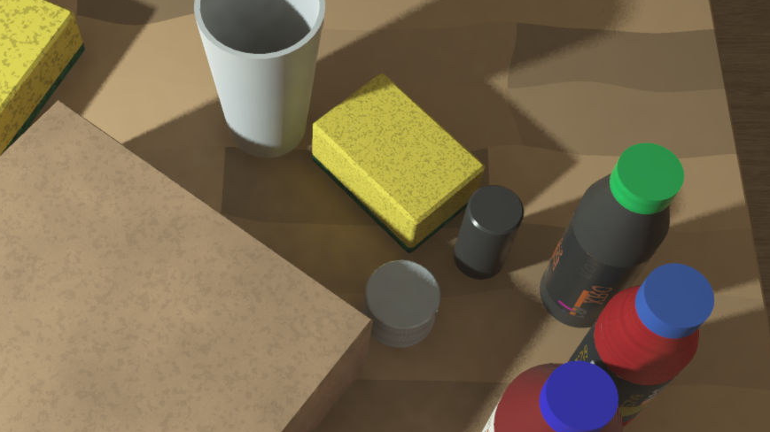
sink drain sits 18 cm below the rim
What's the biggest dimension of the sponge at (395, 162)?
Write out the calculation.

Distance from the camera ≈ 59.6 cm
Opposite edges: (338, 104), (454, 217)
Span in pixels = sqrt((454 - 338)^2 + (217 - 104)^2) = 162 px
Focal length ≈ 1040 px
Physical span = distance from the camera * span in pixels / focal length = 59.6 * 162 / 1040 = 9.3 cm
